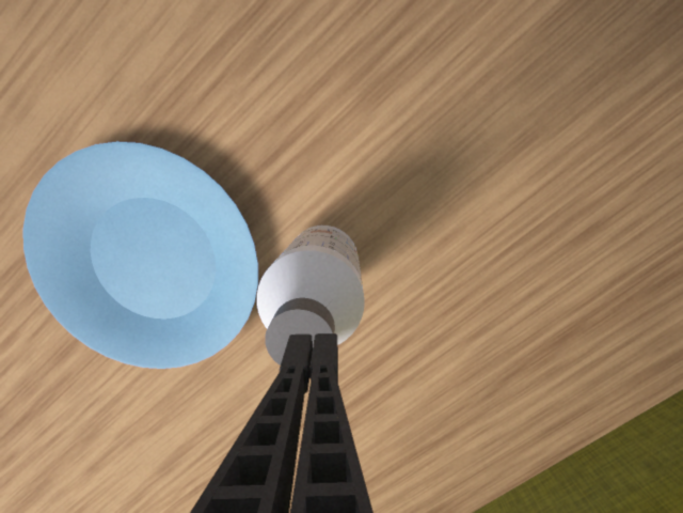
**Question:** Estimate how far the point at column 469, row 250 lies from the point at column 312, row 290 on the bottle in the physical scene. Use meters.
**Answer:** 0.17

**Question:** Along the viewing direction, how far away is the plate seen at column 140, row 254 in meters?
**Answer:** 0.259

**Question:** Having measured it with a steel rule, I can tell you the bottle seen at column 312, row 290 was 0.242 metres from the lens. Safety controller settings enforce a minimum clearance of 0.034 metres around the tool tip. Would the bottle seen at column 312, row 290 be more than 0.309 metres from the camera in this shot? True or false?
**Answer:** false

